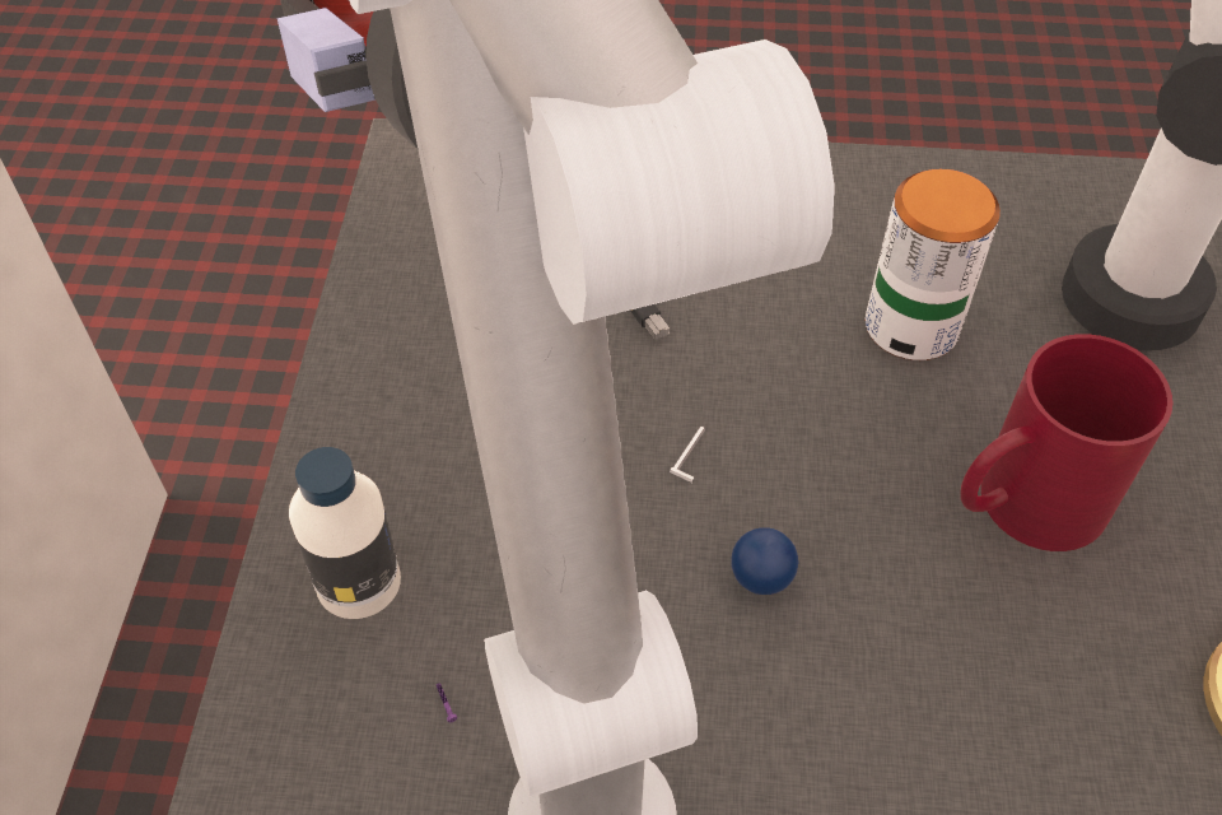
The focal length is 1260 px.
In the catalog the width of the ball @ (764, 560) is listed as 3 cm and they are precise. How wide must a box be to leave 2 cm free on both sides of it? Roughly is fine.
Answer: 7 cm
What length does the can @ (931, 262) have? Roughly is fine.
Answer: approx. 10 cm
